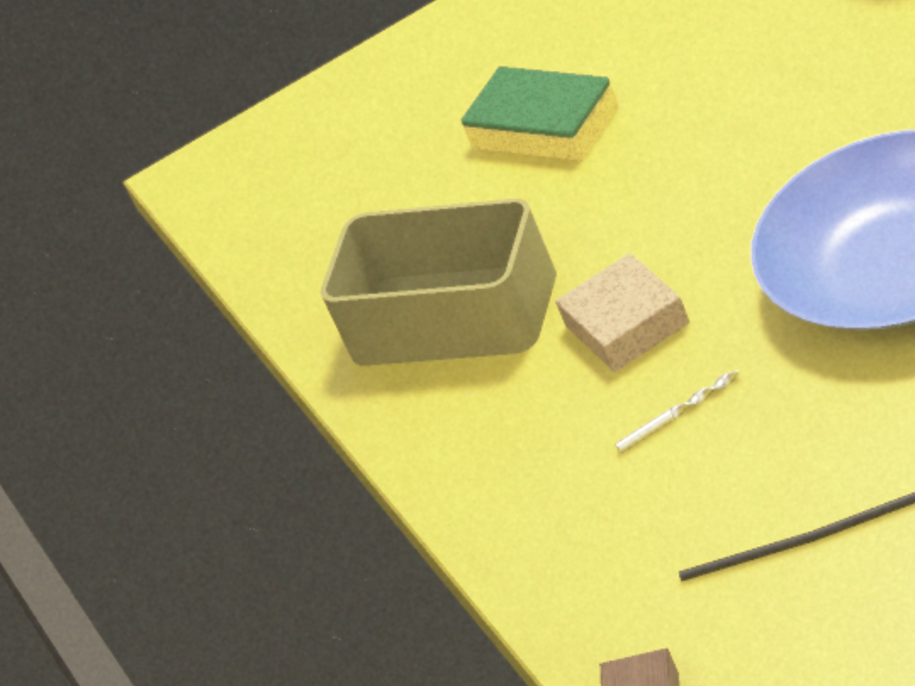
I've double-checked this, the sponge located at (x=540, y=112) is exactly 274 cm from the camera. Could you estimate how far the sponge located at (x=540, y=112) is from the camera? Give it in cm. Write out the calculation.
Depth = 274.0 cm (as stated)
So the depth is 274.0 cm.
